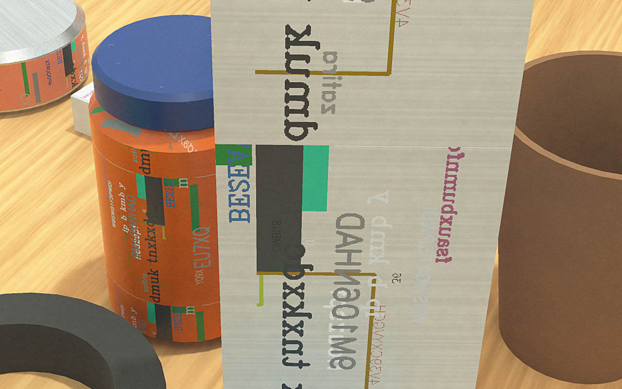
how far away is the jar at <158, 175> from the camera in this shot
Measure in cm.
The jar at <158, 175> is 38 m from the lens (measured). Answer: I think there's been a mix-up: it looks like 38.3 centimeters, not 38 m.
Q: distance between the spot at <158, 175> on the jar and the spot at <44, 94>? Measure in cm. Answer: 20 centimeters.
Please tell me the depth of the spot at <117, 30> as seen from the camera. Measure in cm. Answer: 40.3 centimeters.
